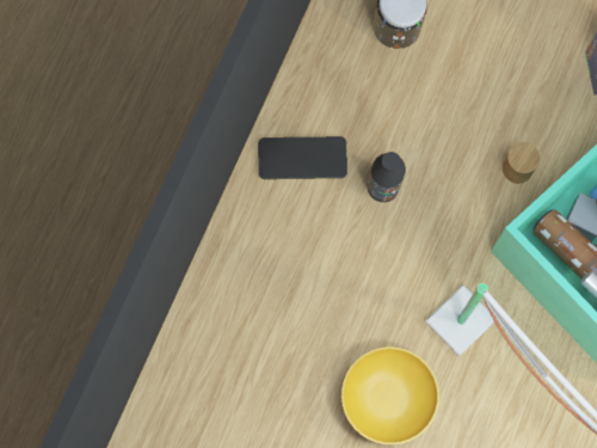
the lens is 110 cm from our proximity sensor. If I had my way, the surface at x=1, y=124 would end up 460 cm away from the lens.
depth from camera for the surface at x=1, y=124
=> 367 cm
